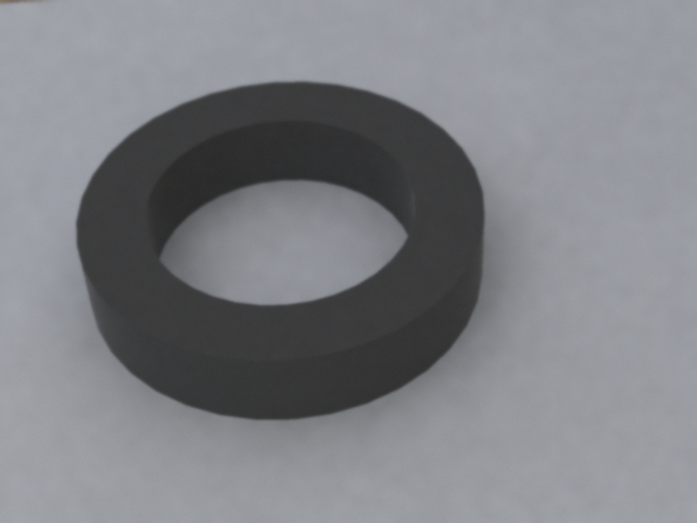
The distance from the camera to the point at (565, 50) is 18.8 in.
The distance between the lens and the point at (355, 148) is 16.4 in.
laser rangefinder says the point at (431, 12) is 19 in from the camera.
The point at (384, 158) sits 15.7 in from the camera.
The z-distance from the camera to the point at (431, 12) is 19 in.
